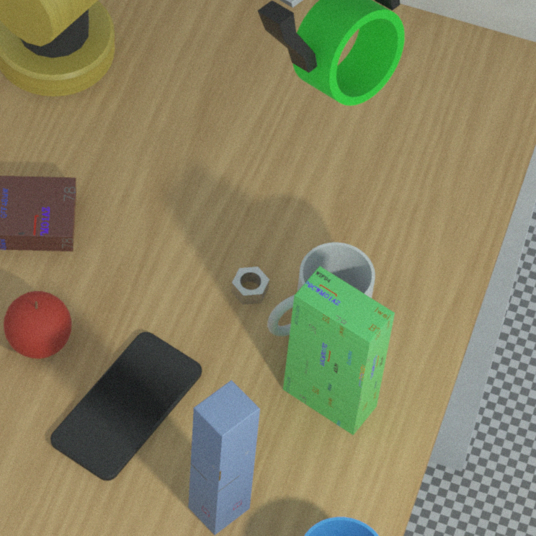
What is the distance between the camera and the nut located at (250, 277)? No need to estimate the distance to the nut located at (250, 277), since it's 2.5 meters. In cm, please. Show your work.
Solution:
Depth = 250.0 cm (given)
There's nothing to calculate: the depth is 250.0 cm.
